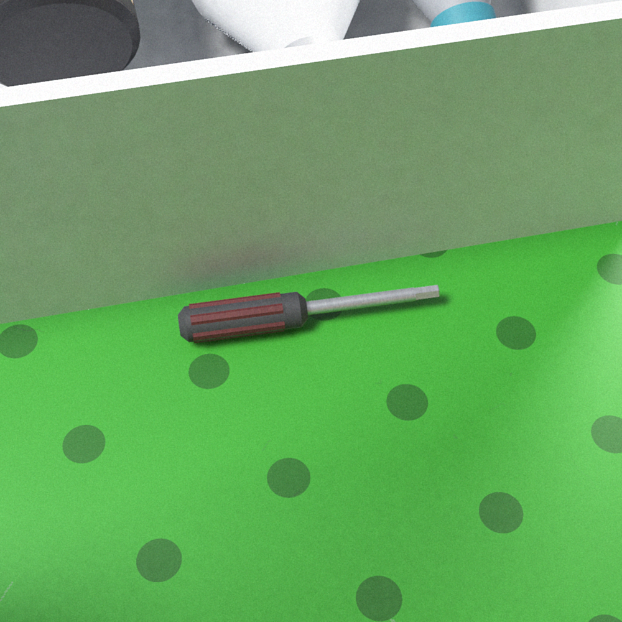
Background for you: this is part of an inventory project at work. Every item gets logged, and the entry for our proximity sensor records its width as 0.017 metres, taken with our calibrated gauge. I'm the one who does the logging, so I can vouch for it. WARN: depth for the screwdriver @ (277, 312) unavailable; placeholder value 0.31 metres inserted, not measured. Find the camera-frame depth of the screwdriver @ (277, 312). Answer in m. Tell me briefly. Depth: 0.428 metres.
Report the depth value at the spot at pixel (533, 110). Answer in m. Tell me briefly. The camera is 0.399 metres from the spot at pixel (533, 110).
